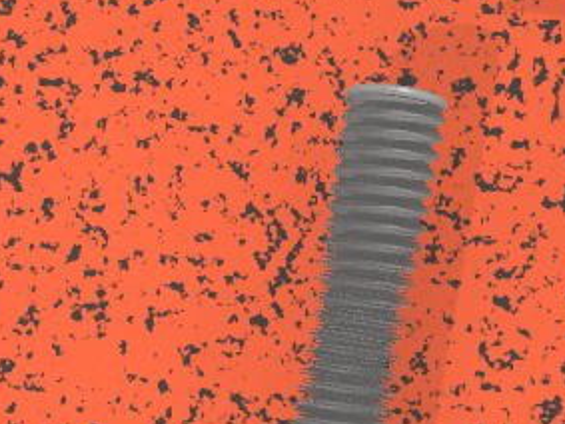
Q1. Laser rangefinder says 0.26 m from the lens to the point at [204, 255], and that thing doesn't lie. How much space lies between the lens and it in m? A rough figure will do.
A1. 0.26 m

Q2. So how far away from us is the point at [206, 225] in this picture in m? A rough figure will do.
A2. 0.26 m

